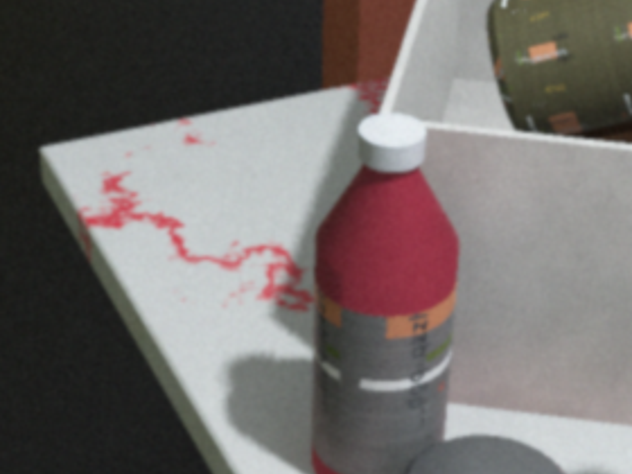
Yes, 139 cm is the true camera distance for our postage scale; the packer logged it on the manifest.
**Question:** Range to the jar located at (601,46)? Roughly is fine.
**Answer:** 75 cm

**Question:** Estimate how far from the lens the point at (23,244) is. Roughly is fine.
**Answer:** 260 cm

